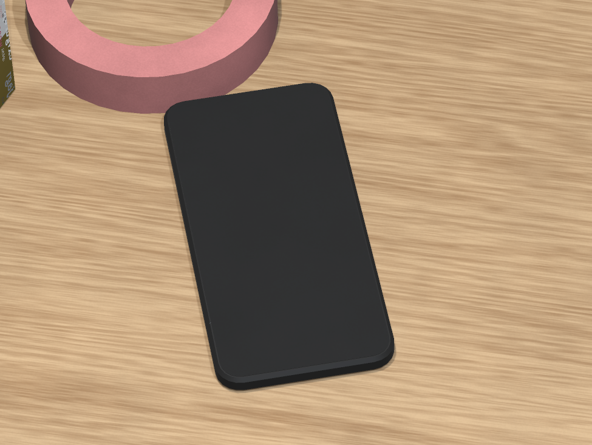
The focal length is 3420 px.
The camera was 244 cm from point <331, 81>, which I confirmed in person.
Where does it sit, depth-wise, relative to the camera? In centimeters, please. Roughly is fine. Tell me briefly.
244 cm.
